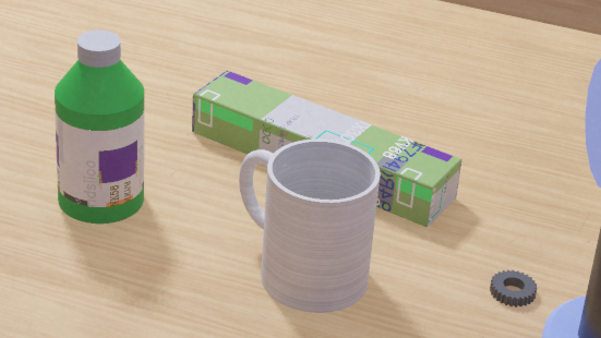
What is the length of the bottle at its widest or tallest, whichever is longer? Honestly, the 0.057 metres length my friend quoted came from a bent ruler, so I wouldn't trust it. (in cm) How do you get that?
Distance from the camera ~ 102.4 cm
Endpoints: (99, 31), (99, 222)
Size in the image = 222 - 31 = 191 px
Focal length ~ 1450 px
Physical size = distance from the camera * size in the image / focal length = 102.4 * 191 / 1450 = 13.5 cm
